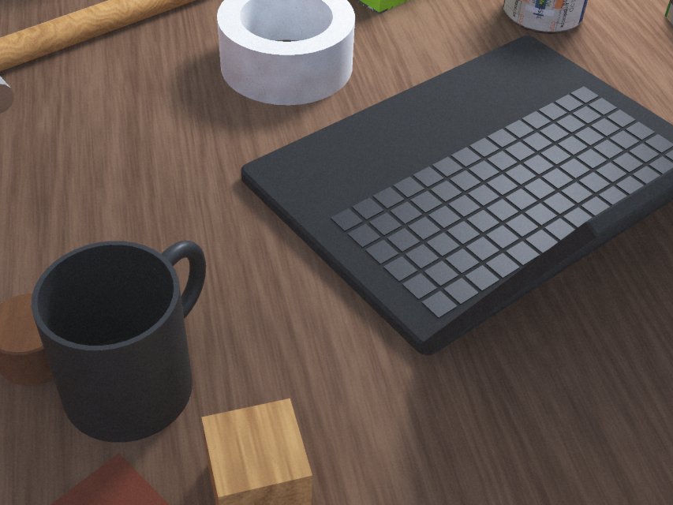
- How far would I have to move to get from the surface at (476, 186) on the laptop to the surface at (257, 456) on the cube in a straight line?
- 286 millimeters
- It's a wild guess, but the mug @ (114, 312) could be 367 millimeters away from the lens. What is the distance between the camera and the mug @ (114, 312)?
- 542 millimeters
